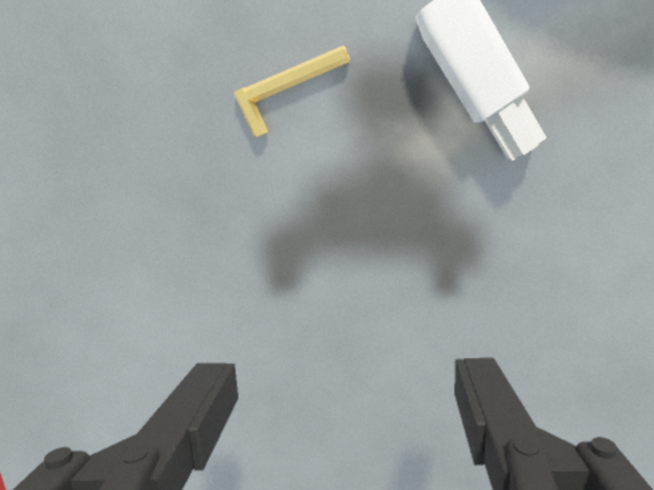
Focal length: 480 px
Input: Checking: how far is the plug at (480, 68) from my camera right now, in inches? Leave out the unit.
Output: 5.1
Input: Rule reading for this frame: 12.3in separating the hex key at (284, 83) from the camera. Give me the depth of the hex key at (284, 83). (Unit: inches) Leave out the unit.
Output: 12.3
